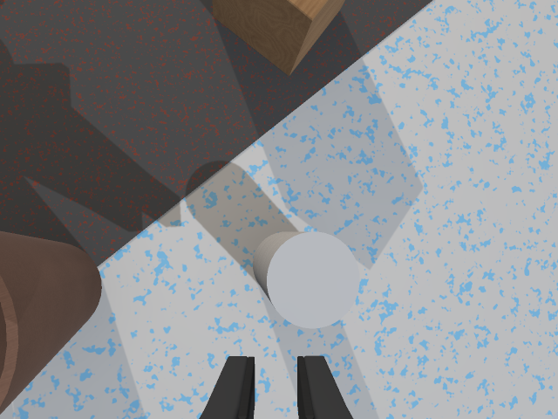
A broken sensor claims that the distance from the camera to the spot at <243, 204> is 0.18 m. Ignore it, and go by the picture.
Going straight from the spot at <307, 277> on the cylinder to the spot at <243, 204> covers 0.08 m.
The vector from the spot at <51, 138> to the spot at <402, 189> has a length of 0.22 m.
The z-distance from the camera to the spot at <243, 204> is 0.21 m.
